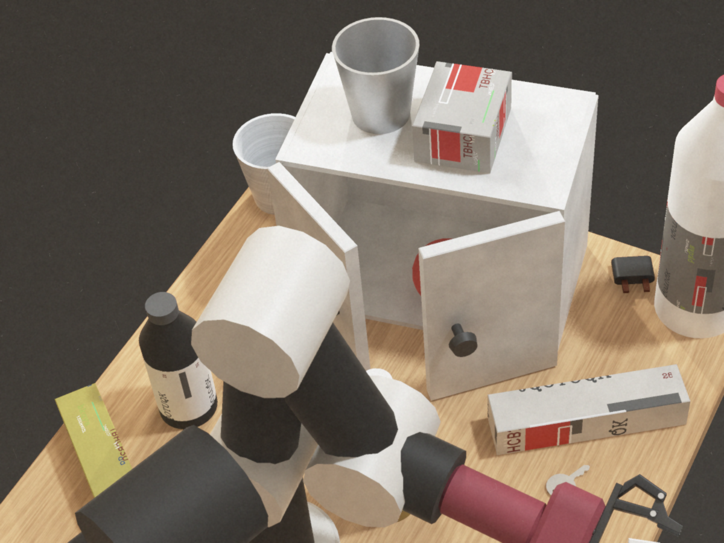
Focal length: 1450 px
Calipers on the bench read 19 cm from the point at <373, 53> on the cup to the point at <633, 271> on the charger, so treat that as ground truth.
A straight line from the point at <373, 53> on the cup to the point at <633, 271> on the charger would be 19 cm long.
